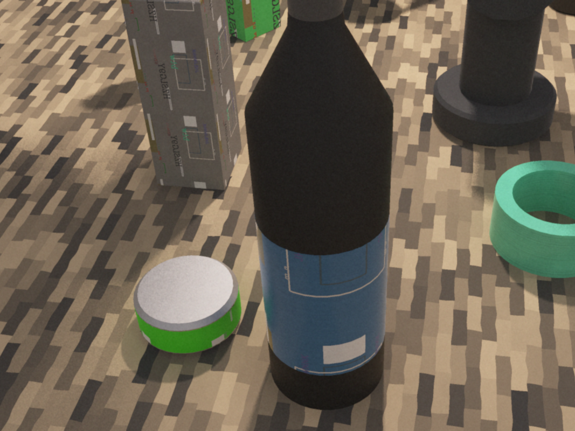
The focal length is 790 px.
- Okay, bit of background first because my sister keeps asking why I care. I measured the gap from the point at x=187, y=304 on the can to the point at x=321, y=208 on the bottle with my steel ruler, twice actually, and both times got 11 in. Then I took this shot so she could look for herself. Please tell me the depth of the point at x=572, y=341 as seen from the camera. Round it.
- approx. 33 in
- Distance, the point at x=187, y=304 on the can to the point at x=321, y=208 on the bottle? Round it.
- 11 in
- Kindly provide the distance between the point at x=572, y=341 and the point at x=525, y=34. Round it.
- approx. 17 in
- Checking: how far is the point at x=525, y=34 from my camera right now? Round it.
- approx. 41 in
